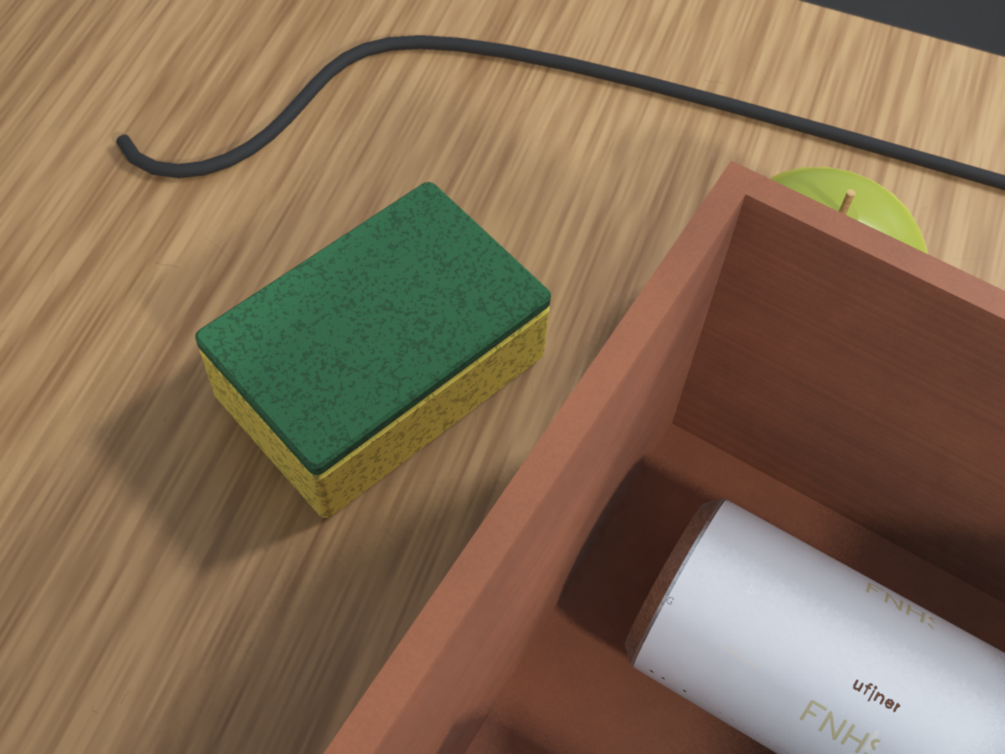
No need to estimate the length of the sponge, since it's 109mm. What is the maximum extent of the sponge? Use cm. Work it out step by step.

Physical size ≈ 10.9 cm (your figure)
There's nothing to calculate: the length is 10.9 cm.
